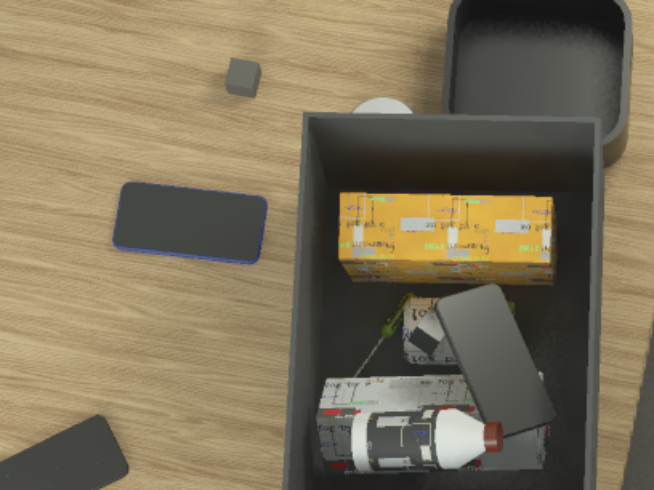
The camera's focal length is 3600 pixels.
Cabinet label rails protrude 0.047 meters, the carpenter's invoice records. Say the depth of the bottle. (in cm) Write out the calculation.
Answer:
Actual size: about 14.9 cm
Opposite edges: (351, 442), (502, 437)
Size in pixels = sqrt((502 - 351)^2 + (442 - 437)^2) = 151 px
Depth = focal length * actual size / size in pixels = 3600 * 14.9 / 151 = 355.2 cm
